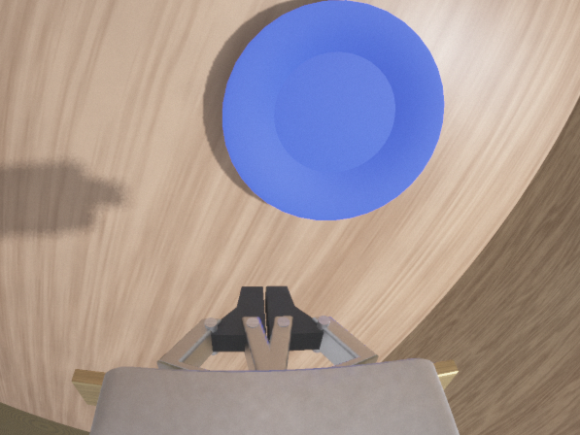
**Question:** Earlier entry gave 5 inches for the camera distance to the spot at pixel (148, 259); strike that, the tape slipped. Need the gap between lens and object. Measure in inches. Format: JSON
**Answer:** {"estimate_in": 11}

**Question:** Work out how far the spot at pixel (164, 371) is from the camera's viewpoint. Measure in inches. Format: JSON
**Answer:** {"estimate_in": 3}

